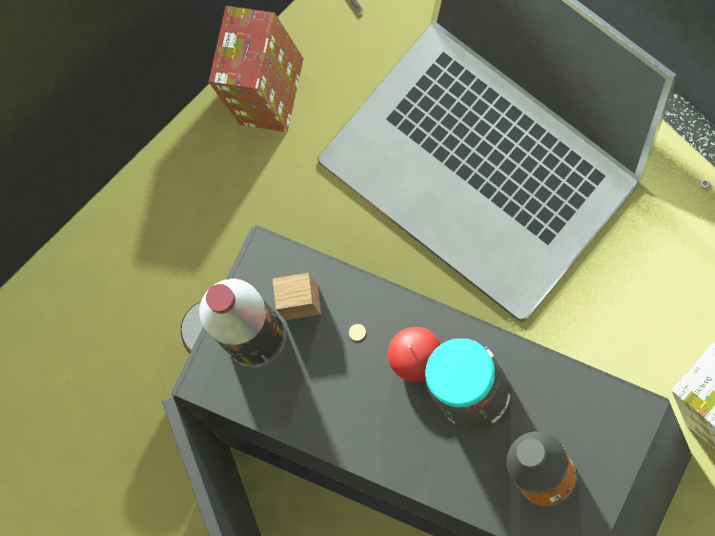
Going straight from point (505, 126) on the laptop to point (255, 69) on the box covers 0.33m.
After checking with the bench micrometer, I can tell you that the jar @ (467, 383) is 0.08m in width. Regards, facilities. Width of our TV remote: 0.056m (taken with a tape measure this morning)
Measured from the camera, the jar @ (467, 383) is 3.7m away.
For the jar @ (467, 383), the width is 0.08m.
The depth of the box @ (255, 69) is 4.09m.
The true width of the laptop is 0.35m.
